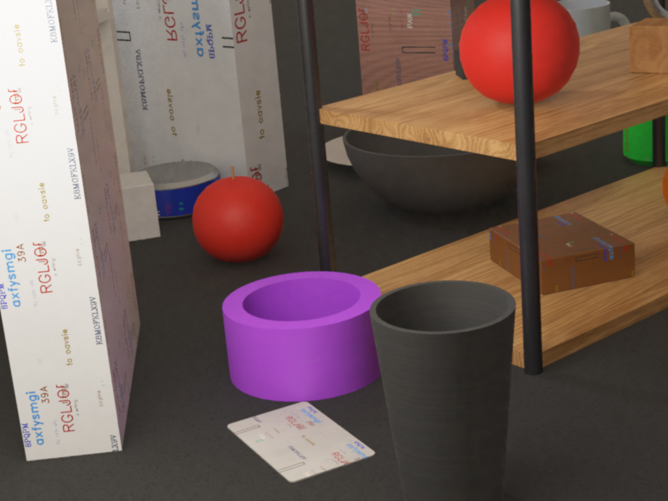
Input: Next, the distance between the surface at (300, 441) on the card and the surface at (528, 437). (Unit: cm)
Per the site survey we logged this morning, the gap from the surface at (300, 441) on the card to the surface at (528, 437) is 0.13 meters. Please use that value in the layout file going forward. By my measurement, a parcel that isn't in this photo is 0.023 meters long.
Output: 13
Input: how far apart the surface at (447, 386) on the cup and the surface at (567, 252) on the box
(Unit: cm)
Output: 32.3
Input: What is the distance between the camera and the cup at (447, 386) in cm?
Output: 62.3
